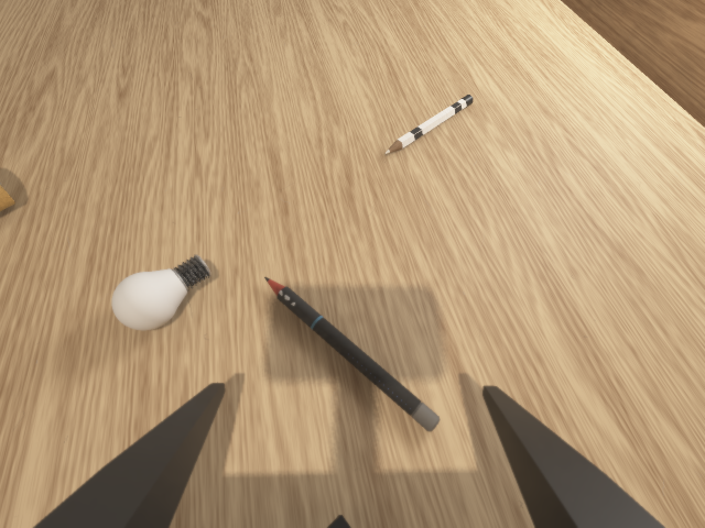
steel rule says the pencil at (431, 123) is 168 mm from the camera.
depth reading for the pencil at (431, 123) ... 168 mm
